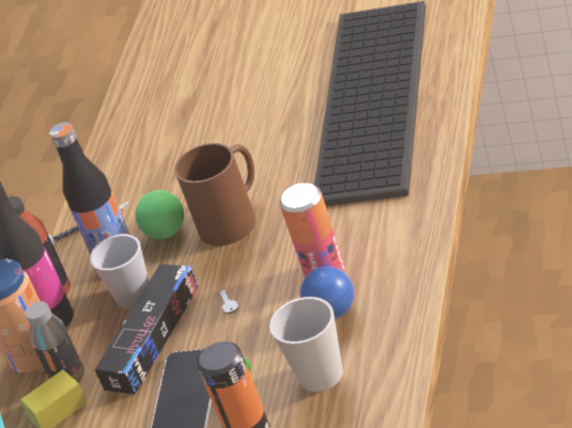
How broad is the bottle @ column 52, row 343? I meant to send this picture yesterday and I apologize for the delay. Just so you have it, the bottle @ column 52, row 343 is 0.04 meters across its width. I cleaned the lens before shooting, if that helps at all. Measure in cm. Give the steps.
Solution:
Physical size = 4.0 cm (your figure)
There's nothing to calculate: the width is 4.0 cm.
